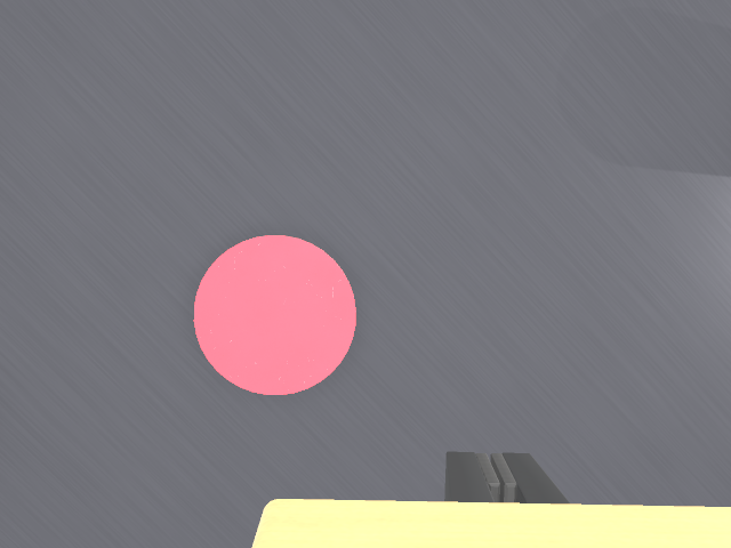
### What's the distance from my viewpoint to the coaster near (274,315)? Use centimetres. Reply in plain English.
Approximately 45.7 cm.

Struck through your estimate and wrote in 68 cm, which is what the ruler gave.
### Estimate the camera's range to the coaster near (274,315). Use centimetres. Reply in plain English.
68 cm.

